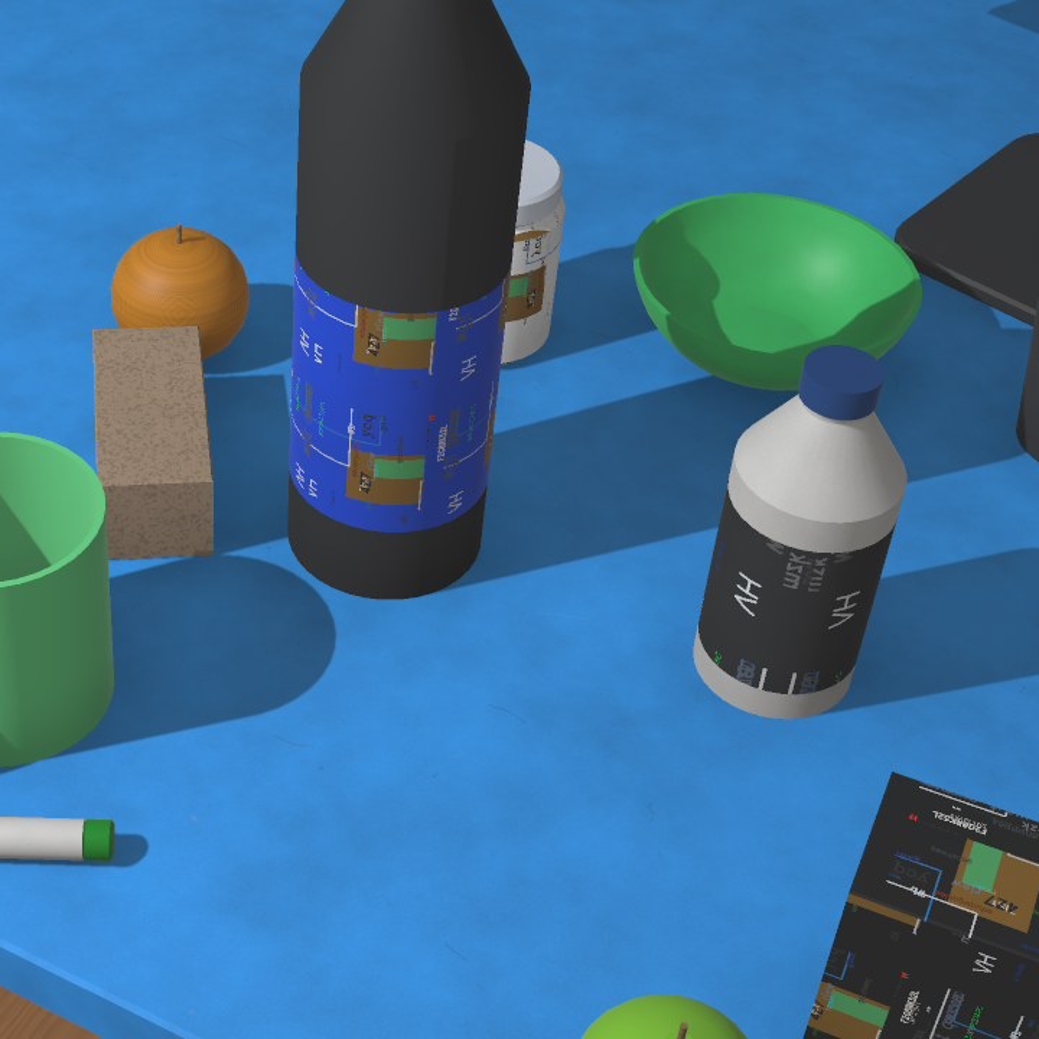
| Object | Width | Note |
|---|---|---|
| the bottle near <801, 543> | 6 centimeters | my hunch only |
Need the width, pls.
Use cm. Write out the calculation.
Distance ≈ 83.2 cm
Endpoints: (721, 508), (887, 554)
Span in pixels = √((887 - 721)² + (554 - 508)²) = 172 px
Focal length ≈ 2110 px
Actual span = distance × span in pixels / focal length = 83.2 × 172 / 2110 = 6.8 cm
